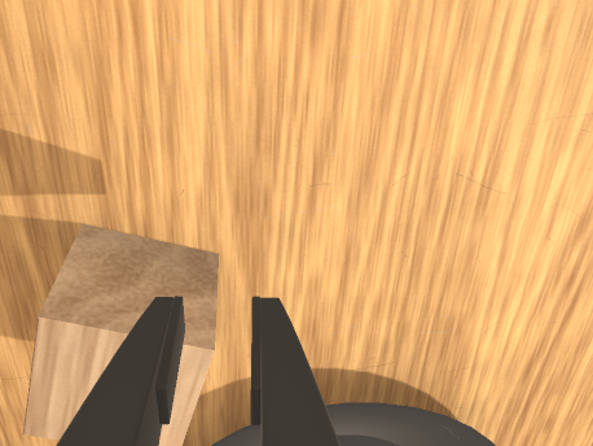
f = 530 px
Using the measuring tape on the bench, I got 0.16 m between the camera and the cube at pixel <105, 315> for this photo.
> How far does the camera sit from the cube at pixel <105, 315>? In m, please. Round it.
0.16
